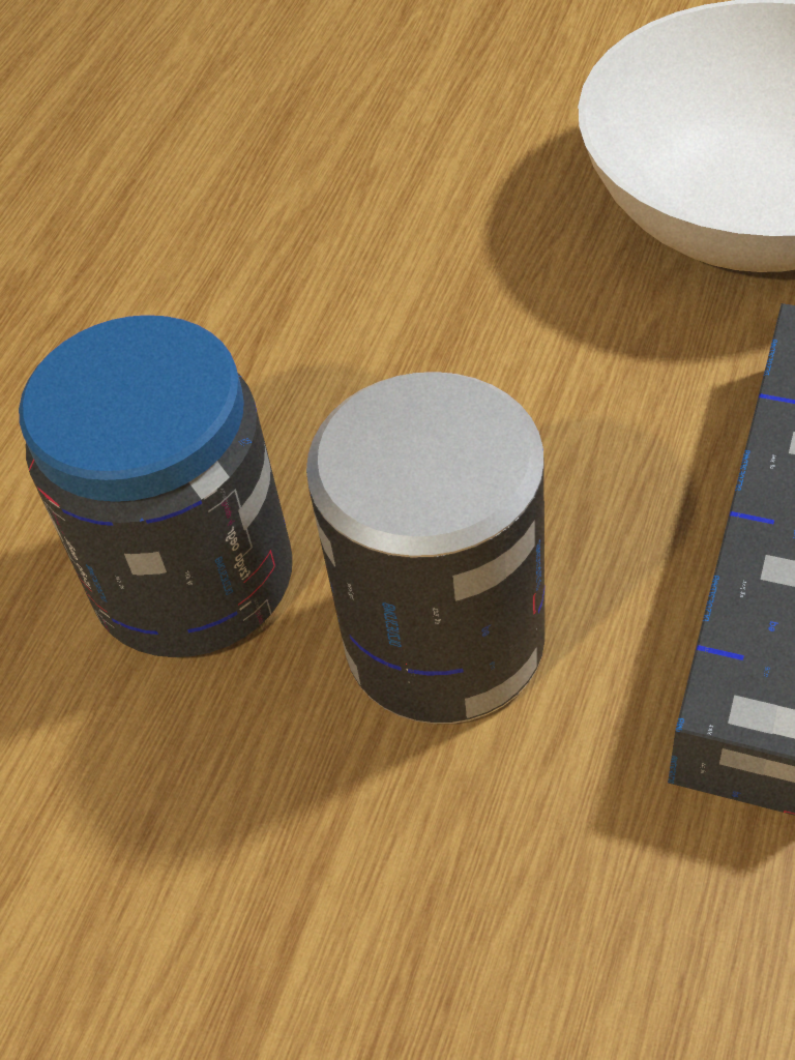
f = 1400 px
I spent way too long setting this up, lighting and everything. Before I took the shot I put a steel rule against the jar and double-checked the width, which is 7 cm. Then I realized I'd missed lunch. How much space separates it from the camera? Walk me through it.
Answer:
Physical size = 7.0 cm (from the question)
Opposite edges: (57, 534), (263, 437)
Size in the image = √((263 - 57)² + (534 - 437)²) = 228 px
Distance from the camera = focal length × physical size / size in the image = 1400 × 7.0 / 228 = 43.0 cm
